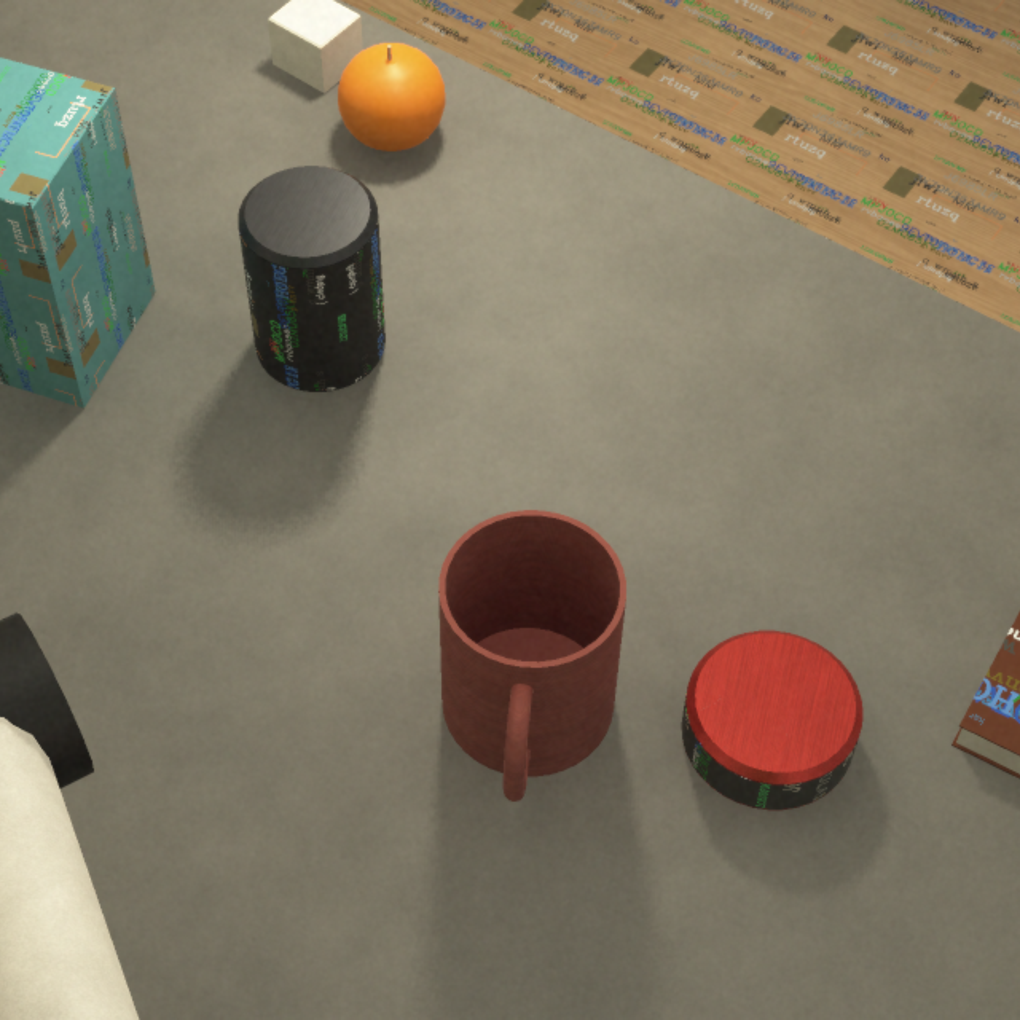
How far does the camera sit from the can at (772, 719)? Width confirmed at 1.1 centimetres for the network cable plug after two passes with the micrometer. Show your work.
True size ≈ 8.3 cm
Opposite edges: (687, 692), (855, 748)
Apparent size = √((855 − 687)² + (748 − 692)²) = 177 px
Focal length ≈ 1990 px
Depth = focal length × true size ÷ apparent size = 1990 × 8.3 ÷ 177 = 93.3 cm
